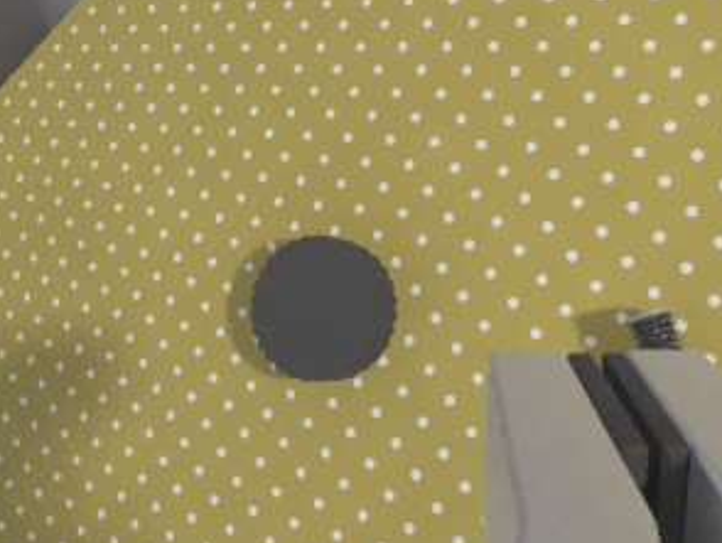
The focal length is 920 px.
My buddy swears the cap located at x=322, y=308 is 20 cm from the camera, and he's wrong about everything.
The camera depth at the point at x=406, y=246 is 26.5 cm.
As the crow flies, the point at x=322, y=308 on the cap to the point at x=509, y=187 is 6.2 cm.
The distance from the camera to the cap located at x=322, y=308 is 26 cm.
